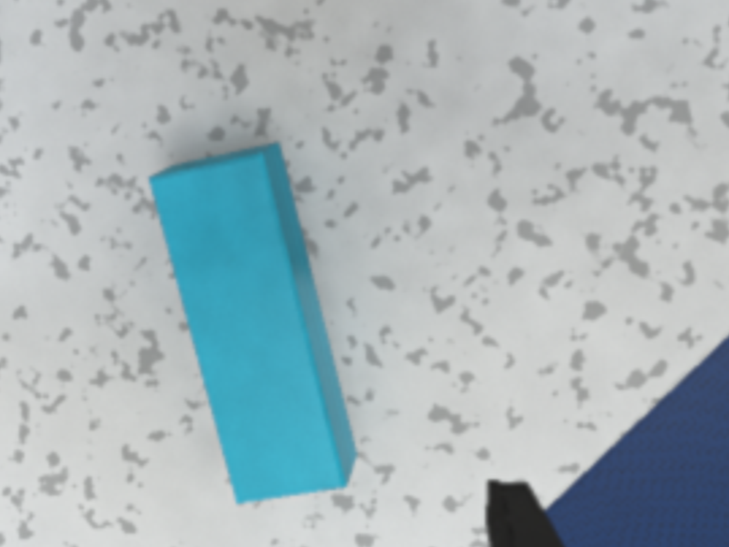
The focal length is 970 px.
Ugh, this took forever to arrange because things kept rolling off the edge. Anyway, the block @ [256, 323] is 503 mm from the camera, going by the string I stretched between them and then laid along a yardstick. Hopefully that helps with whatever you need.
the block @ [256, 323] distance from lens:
503 mm
